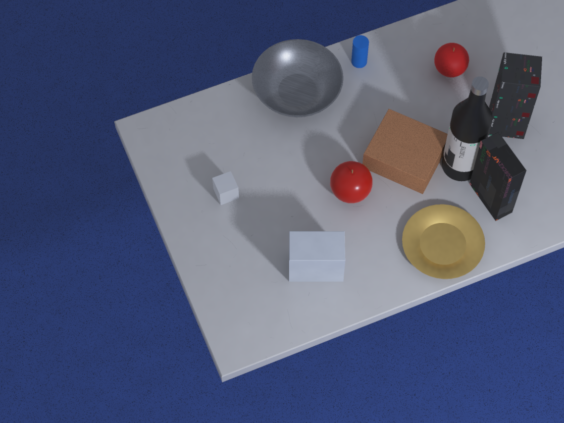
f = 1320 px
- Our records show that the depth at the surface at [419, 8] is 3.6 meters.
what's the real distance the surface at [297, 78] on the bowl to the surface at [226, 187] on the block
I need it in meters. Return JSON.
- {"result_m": 0.3}
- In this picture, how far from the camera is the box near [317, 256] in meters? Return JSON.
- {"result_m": 2.4}
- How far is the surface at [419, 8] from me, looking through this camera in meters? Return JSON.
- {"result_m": 3.6}
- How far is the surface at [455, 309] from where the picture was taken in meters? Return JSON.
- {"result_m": 3.2}
